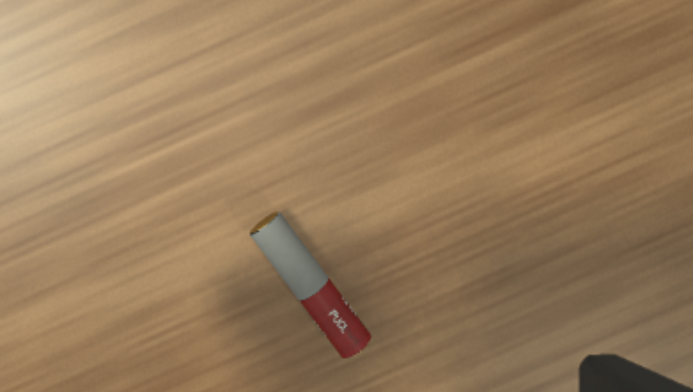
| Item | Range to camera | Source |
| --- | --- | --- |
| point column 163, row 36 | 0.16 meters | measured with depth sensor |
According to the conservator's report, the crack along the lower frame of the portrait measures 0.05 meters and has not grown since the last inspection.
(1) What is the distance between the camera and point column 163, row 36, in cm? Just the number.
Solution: 16
